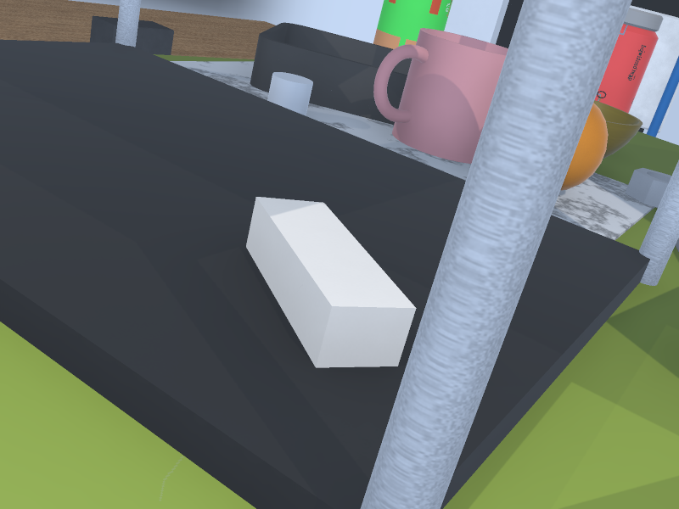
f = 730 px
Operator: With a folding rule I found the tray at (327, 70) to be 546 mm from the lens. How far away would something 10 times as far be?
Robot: That comes to 5460 mm.
